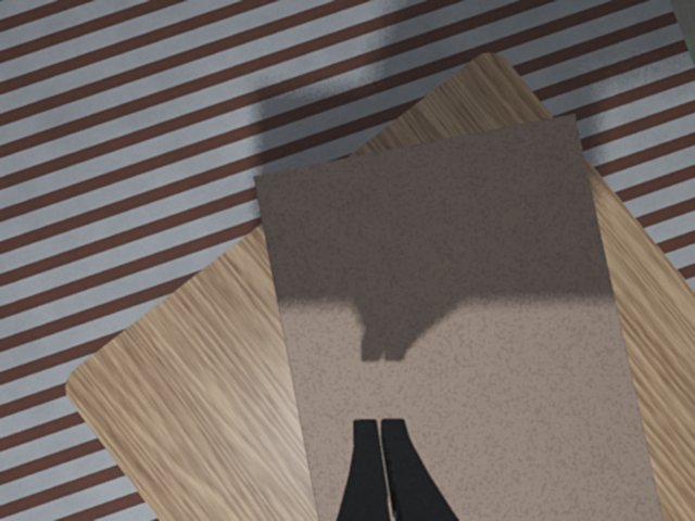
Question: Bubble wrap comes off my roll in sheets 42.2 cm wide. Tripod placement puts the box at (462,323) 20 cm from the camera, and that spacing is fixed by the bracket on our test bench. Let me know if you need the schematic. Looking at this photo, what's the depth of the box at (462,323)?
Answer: 20 cm

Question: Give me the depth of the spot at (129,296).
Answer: about 28.7 cm

